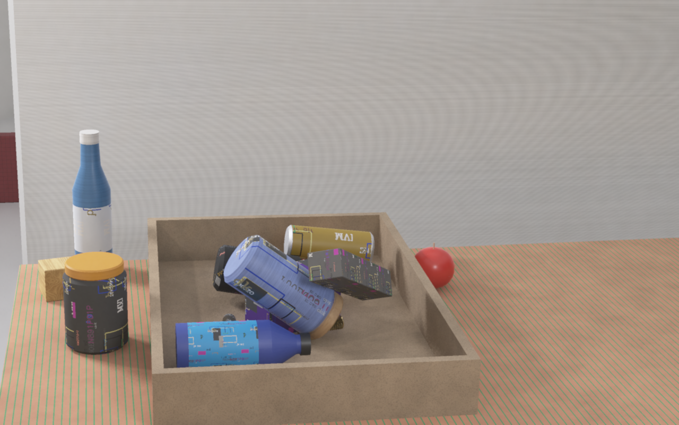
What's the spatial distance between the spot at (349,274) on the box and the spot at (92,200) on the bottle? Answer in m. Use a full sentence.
The Euclidean distance from the spot at (349,274) on the box to the spot at (92,200) on the bottle measures 0.53 m.
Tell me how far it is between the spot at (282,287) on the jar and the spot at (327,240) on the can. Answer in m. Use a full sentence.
A string stretched from the spot at (282,287) on the jar to the spot at (327,240) on the can would measure 0.28 m.
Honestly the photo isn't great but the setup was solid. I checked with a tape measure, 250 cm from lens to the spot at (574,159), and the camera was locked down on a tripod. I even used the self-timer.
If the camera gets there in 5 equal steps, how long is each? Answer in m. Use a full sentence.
That comes to 0.5 m.
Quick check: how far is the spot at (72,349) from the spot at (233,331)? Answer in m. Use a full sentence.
Measured point to point, the spot at (72,349) and the spot at (233,331) are 0.24 m apart.
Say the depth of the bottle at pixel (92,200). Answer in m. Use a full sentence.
Seen from the camera, the bottle at pixel (92,200) lies at a depth of 1.89 m.
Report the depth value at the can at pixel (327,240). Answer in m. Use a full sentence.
In camera coordinates, the can at pixel (327,240) has a depth of 1.85 m.
